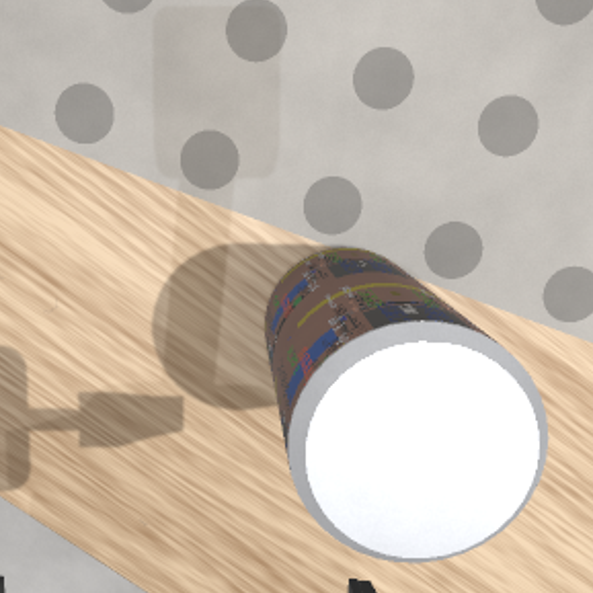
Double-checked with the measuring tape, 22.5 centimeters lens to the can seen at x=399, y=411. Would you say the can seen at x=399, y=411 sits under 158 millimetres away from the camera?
No.
